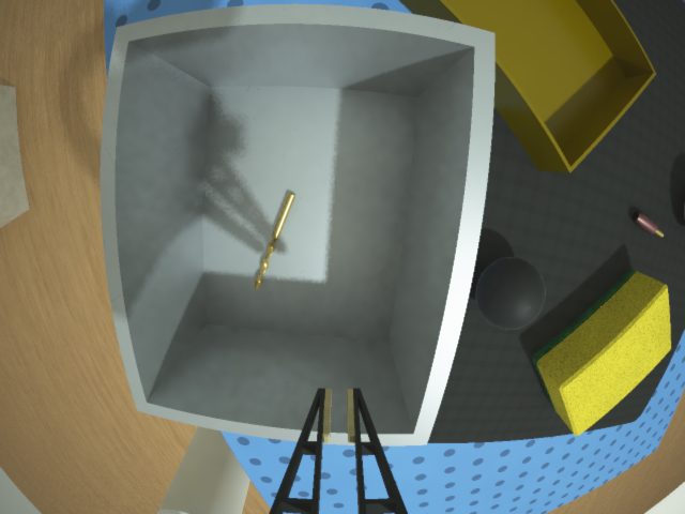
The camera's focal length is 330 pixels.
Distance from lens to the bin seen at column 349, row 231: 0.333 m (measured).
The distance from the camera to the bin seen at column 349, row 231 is 0.333 m.
